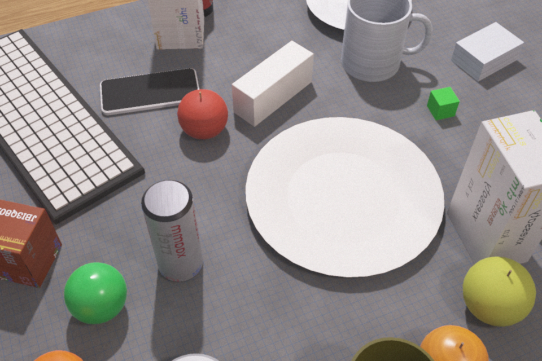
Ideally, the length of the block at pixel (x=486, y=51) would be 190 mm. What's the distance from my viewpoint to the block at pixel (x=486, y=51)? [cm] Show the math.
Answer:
Real span: about 9.3 cm
Endpoints: (459, 66), (514, 35)
Span in the image = sqrt((514 - 459)^2 + (66 - 35)^2) = 63 px
Focal length: about 650 px
Distance = focal length * real span / span in the image = 650 * 9.3 / 63 = 96.0 cm
